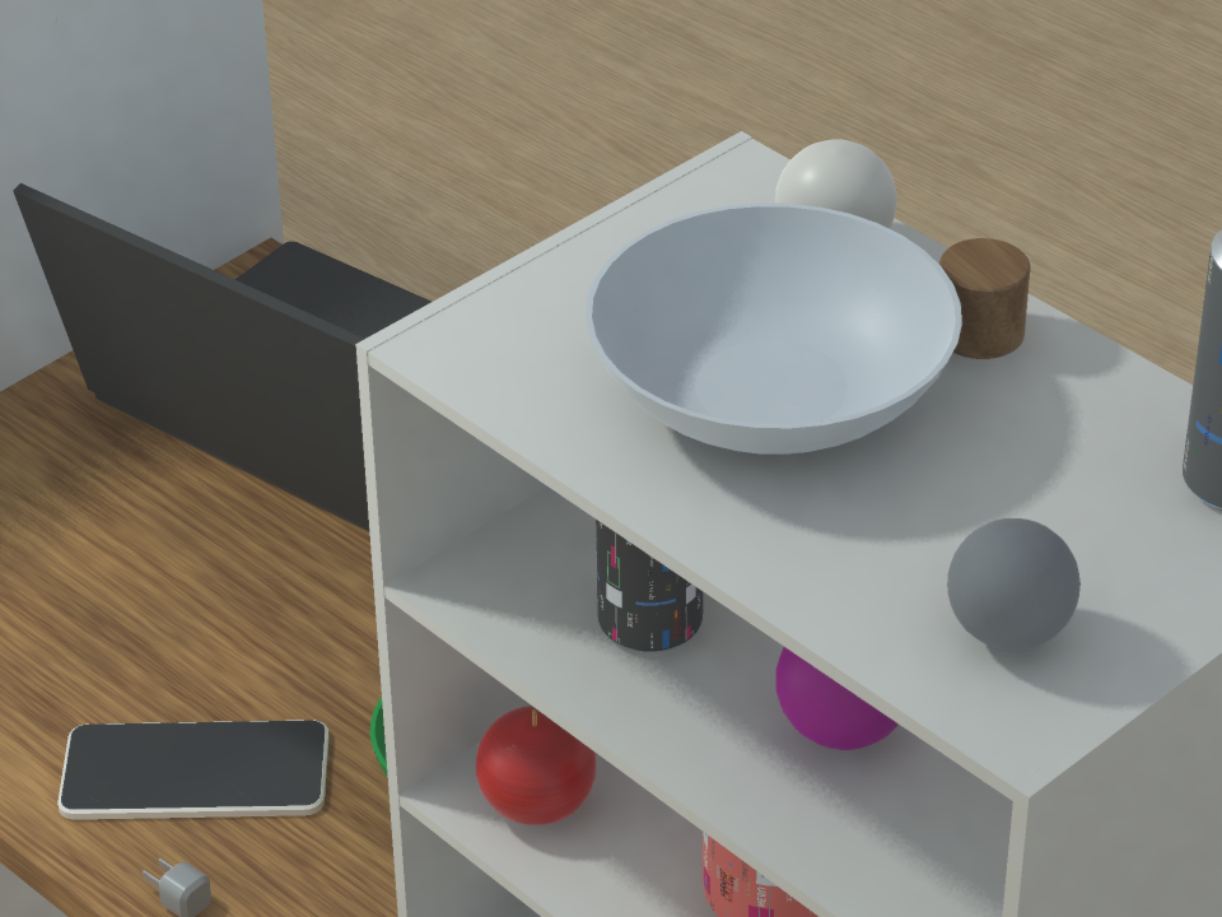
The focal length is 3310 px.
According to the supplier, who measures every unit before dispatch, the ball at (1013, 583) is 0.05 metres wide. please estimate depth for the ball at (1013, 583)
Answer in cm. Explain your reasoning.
True span = 5.0 cm (your figure)
Opposite edges: (954, 613), (1072, 555)
Apparent span = √((1072 − 954)² + (613 − 555)²) = 131 px
Distance = focal length × true span / apparent span = 3310 × 5.0 / 131 = 126.3 cm
